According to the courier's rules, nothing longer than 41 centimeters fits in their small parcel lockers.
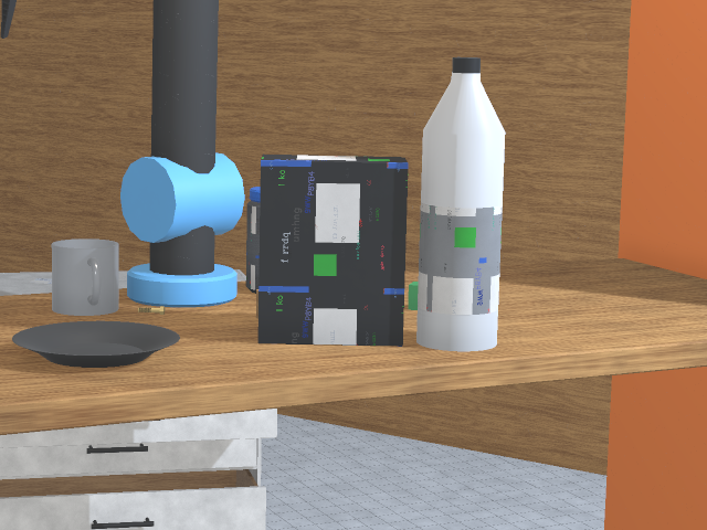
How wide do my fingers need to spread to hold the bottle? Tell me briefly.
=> The true width of the bottle is 9 centimeters.
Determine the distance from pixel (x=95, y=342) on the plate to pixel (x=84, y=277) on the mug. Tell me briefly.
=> The distance from pixel (x=95, y=342) on the plate to pixel (x=84, y=277) on the mug is 17 centimeters.
